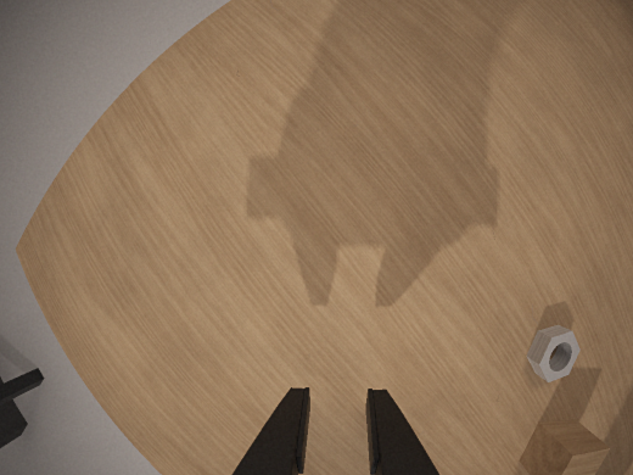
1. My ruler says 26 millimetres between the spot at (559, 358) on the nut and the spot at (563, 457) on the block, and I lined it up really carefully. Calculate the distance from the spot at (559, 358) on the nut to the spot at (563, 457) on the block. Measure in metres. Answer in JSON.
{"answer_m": 0.026}
